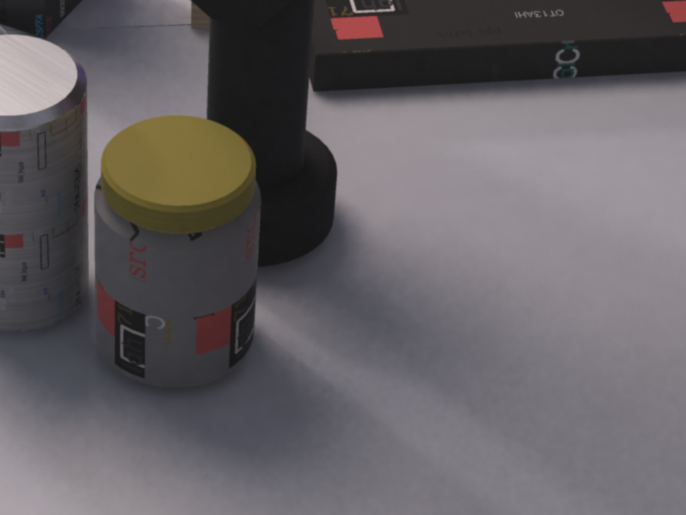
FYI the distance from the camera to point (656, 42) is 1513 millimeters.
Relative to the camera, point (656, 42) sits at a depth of 1513 millimeters.
